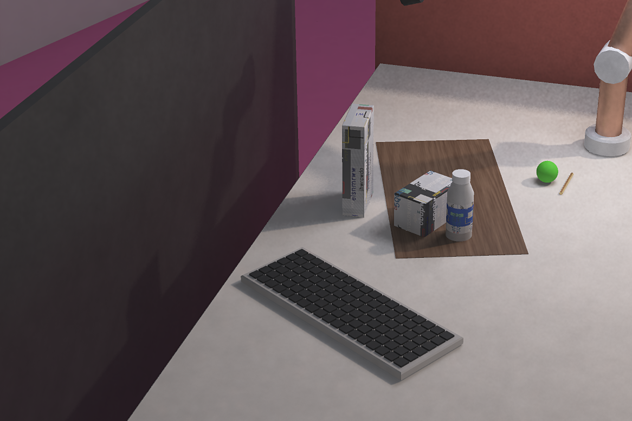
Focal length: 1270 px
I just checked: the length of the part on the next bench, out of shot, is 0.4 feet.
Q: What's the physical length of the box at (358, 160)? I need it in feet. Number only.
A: 0.6
